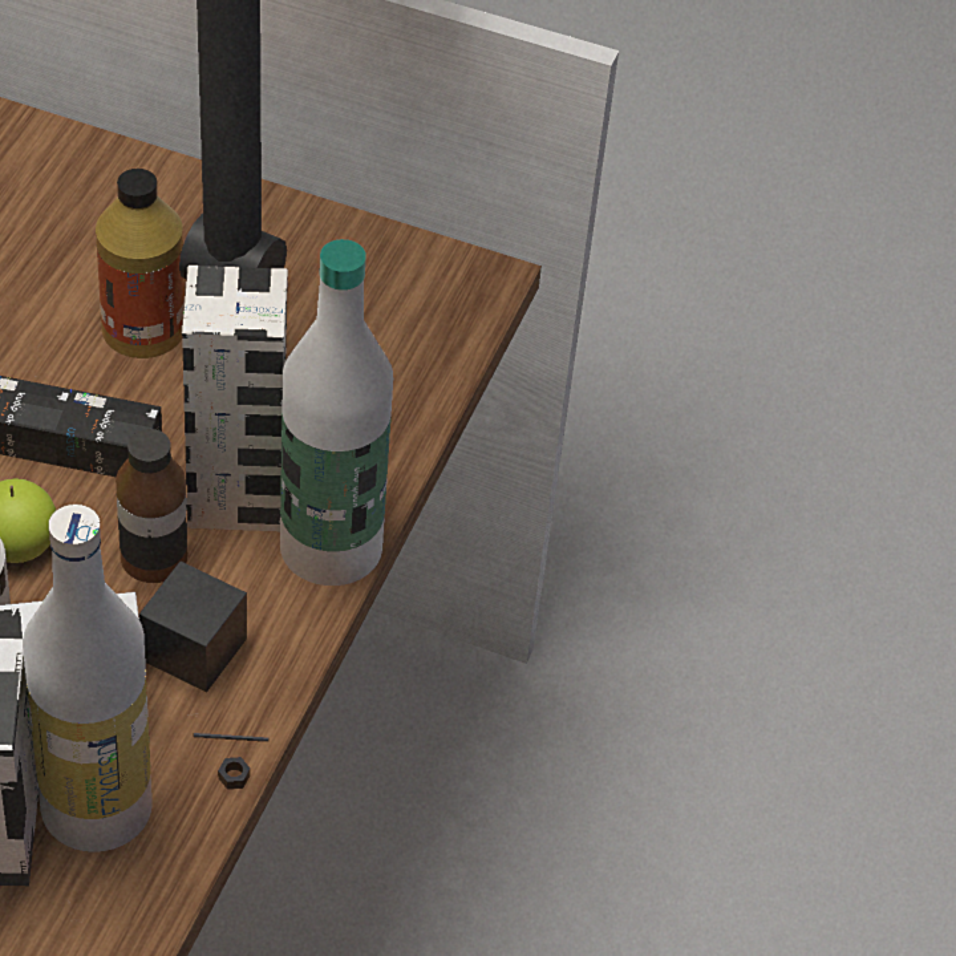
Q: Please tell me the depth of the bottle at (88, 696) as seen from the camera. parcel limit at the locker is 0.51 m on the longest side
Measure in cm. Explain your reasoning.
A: Real size ~ 7.4 cm
Opposite edges: (27, 681), (145, 675)
Size in the image = sqrt((145 - 27)**2 + (681 - 675)**2) = 118 px
Focal length ~ 2570 px
Depth = focal length * real size / size in the image = 2570 * 7.4 / 118 = 161.2 cm
